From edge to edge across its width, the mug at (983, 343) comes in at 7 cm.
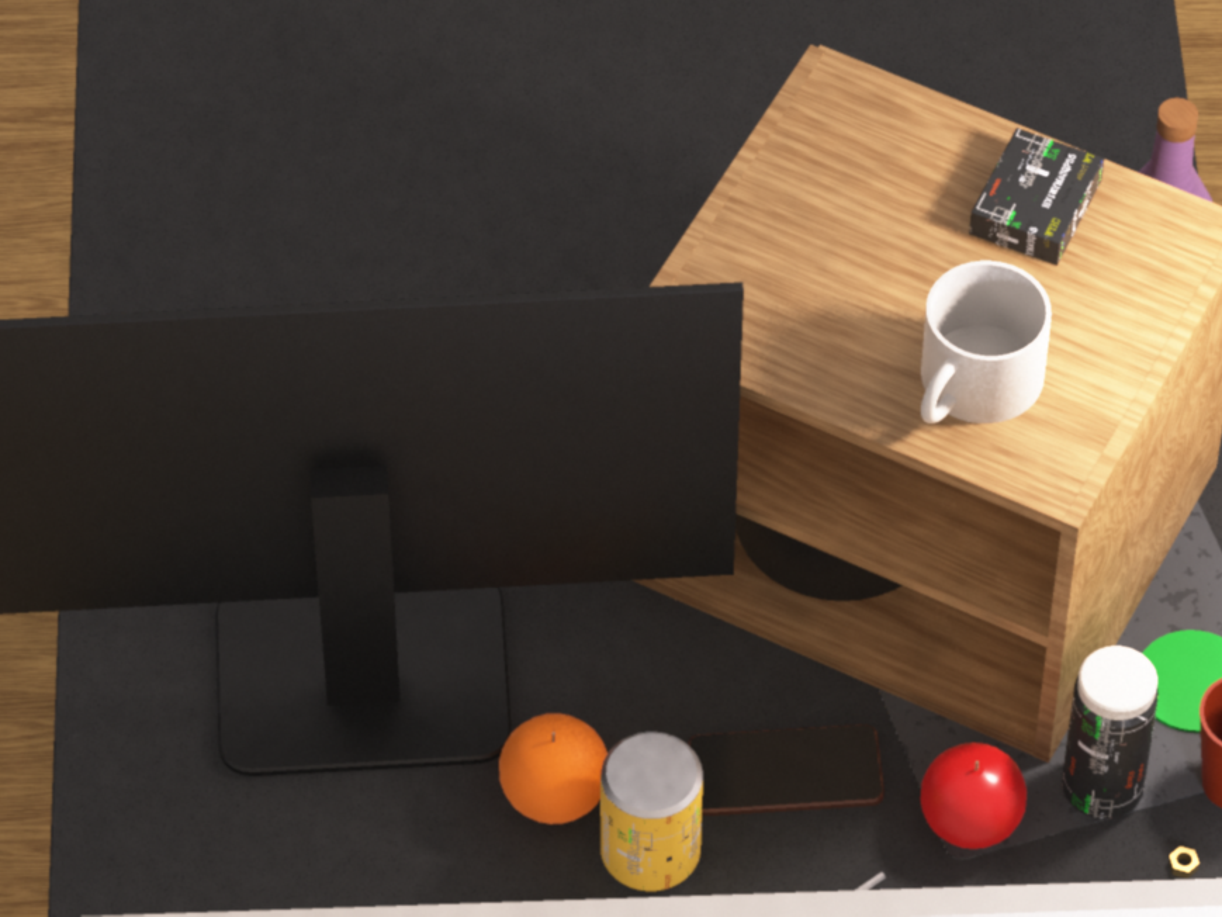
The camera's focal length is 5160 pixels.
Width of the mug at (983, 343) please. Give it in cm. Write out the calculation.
True span = 7.0 cm (your figure)
Answer: 7.0 cm
